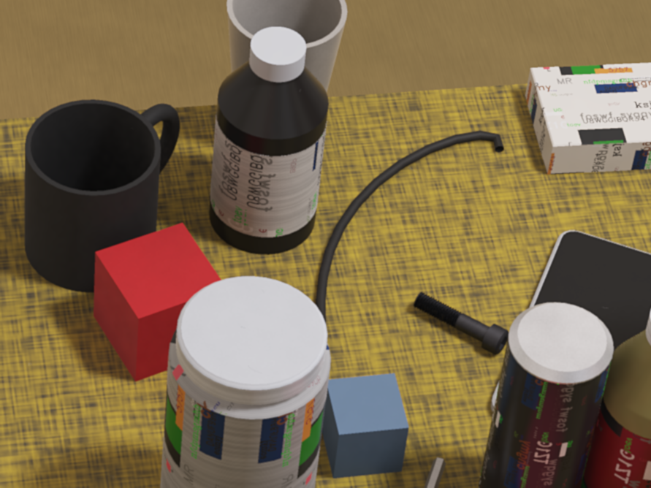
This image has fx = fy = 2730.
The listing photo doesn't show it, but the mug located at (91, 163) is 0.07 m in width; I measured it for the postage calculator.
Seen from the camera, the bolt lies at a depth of 1.48 m.
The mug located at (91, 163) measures 0.07 m across.
